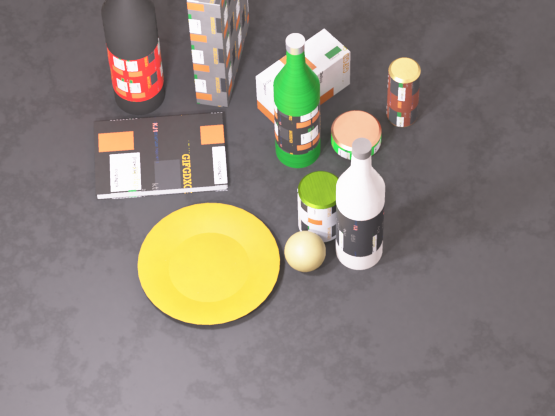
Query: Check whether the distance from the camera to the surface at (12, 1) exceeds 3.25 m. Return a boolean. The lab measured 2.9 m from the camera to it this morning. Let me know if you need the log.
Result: false
